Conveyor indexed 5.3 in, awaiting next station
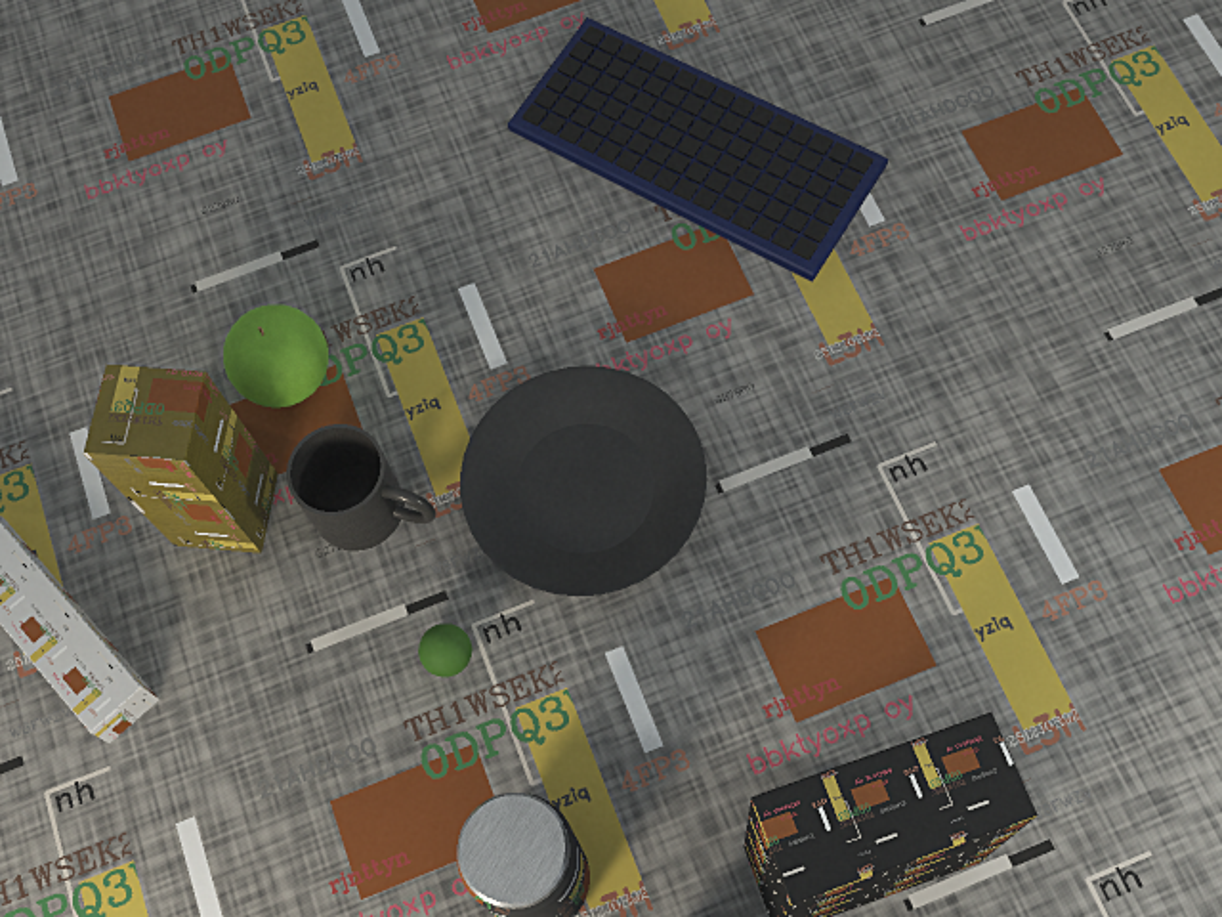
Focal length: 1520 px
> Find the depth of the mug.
~47.4 in.
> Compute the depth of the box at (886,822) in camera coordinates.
~34.7 in.
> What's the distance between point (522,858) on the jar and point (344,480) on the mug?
~15.1 in.
